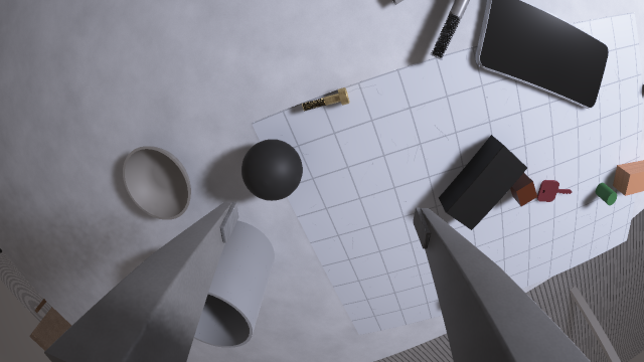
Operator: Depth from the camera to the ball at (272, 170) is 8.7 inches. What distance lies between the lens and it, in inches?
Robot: 8.7 inches.
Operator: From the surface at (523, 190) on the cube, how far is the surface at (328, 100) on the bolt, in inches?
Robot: About 7.3 inches.
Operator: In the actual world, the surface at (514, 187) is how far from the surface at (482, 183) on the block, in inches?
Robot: About 1.8 inches.
